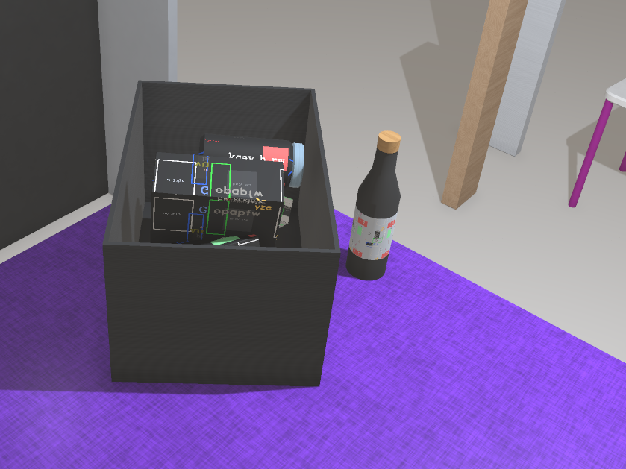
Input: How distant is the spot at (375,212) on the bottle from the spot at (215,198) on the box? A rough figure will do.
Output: 26 cm
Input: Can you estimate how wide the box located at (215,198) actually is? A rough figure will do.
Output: 10 cm
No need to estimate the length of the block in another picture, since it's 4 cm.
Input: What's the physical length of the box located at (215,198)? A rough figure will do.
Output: 16 cm
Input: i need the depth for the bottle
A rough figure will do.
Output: 111 cm
